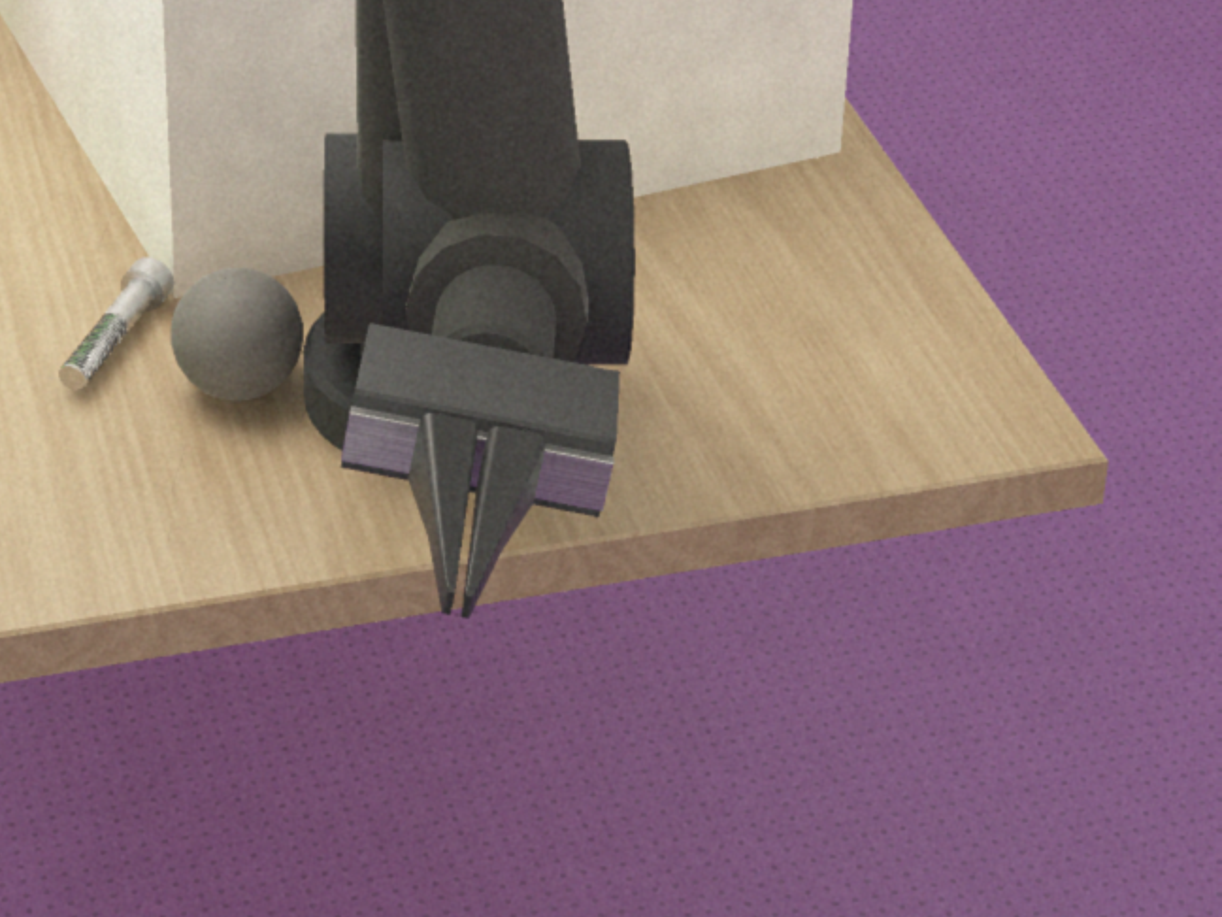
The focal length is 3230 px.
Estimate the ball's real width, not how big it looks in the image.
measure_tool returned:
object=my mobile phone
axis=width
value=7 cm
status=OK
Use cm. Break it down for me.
Distance from the camera ≈ 160.2 cm
Edges: (170, 333), (302, 333)
Size in pixels = 302 - 170 = 132 px
Real size = distance from the camera × size in pixels / focal length = 160.2 × 132 / 3230 = 6.5 cm
